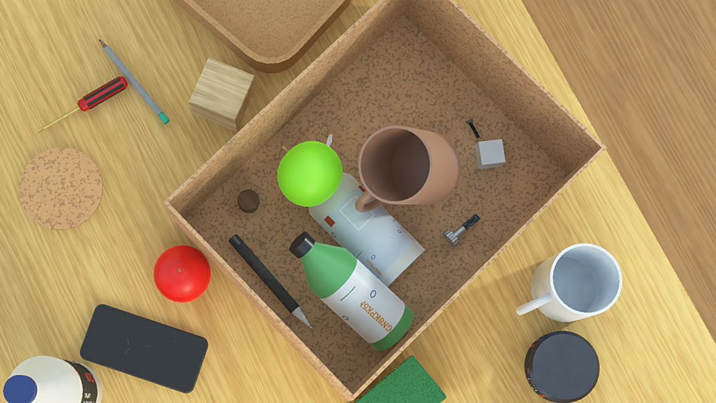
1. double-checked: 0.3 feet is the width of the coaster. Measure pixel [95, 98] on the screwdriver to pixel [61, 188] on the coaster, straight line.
Approx. 0.4 feet.
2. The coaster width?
0.3 feet.
